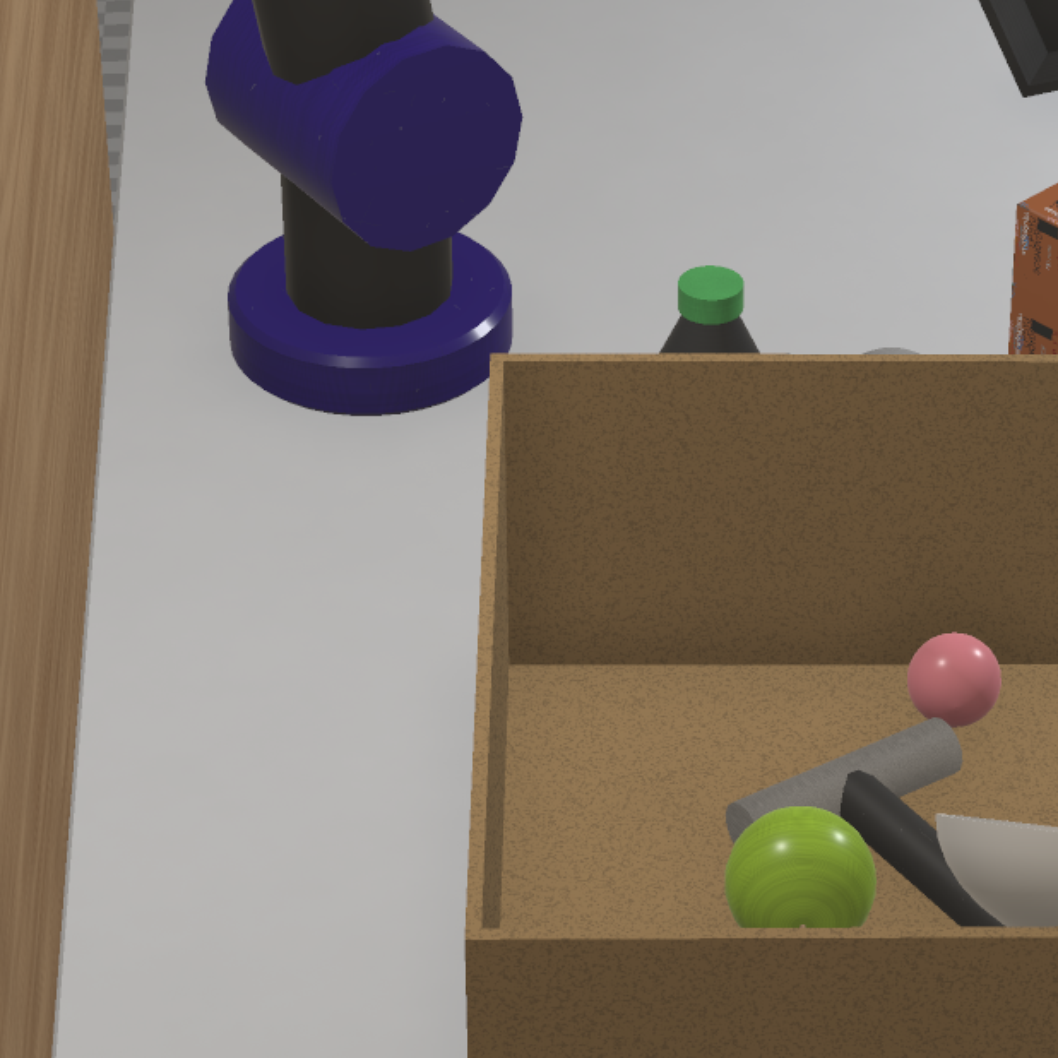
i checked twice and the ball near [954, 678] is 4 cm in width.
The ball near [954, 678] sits 193 cm from the camera.
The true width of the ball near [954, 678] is 4 cm.
